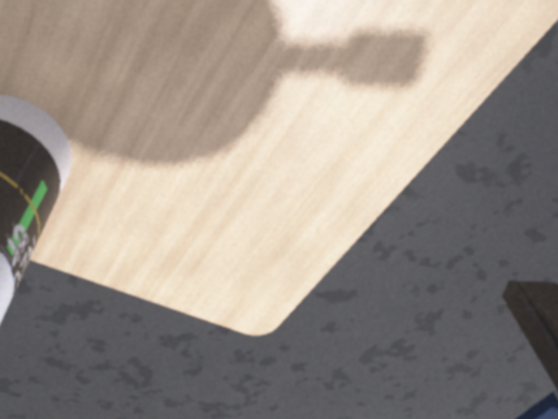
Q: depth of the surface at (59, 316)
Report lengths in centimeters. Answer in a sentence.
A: Measured from the camera, the surface at (59, 316) is 21.9 cm away.
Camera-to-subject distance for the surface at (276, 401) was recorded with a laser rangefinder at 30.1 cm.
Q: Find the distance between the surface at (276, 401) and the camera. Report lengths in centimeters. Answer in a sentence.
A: The distance from the camera to the surface at (276, 401) is 30.1 cm.
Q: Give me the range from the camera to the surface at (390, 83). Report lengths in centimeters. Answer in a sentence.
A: Along the camera's viewing axis, the surface at (390, 83) is 17.9 cm out.
